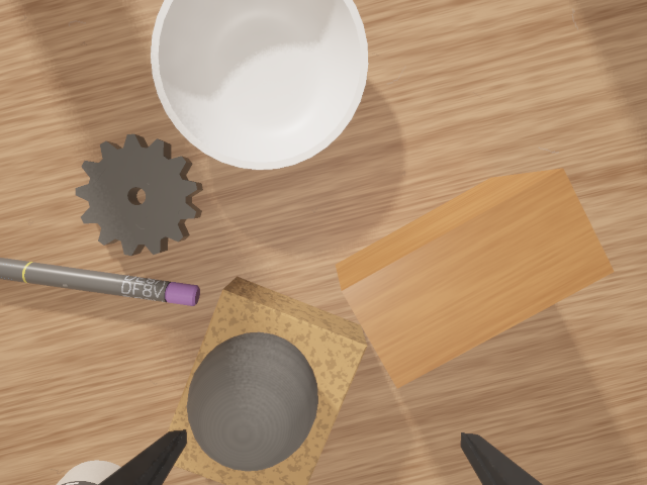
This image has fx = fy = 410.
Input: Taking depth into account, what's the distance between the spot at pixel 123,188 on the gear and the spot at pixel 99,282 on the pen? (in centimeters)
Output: Around 4.4 cm.
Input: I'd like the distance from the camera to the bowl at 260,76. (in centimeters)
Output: Around 18.1 cm.
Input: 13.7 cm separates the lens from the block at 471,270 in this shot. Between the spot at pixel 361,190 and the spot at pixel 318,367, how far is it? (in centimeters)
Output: Around 8.2 cm.
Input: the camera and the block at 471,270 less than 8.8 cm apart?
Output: No.
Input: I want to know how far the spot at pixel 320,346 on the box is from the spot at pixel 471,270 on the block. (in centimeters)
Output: Around 6.8 cm.
